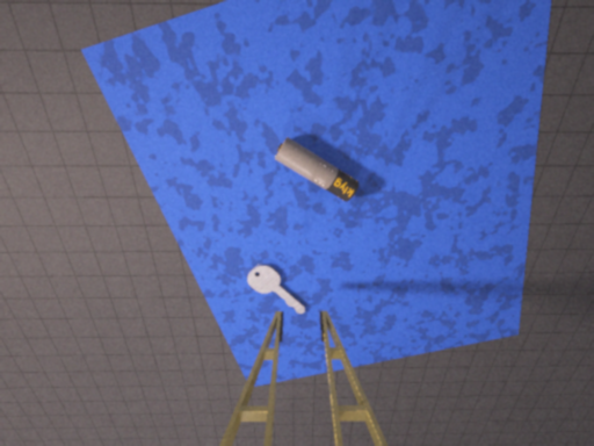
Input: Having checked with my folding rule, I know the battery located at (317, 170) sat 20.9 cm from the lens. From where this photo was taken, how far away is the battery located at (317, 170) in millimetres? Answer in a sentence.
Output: The depth is 209 millimetres.
